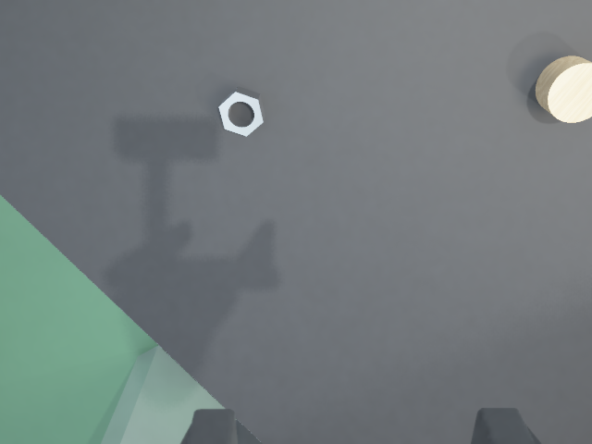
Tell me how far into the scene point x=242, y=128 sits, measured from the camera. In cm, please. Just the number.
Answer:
32.7
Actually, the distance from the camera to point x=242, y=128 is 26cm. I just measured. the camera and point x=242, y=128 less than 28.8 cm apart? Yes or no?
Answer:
Yes
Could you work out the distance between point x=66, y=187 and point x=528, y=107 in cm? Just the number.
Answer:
25.7
